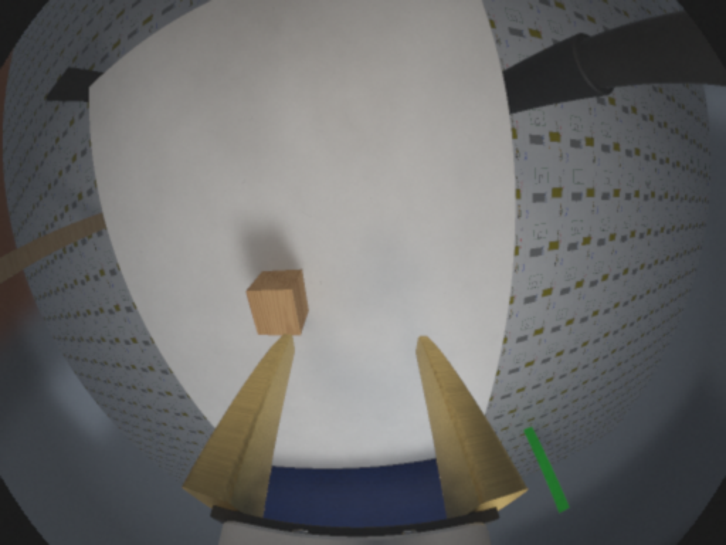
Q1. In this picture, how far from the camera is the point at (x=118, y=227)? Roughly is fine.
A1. around 25 cm

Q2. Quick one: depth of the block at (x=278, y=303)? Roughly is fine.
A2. around 24 cm

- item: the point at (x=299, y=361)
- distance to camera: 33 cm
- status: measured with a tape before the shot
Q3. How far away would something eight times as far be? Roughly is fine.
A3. 264 cm

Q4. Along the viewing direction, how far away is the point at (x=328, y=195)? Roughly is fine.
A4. around 25 cm

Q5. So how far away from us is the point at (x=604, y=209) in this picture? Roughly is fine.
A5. around 110 cm

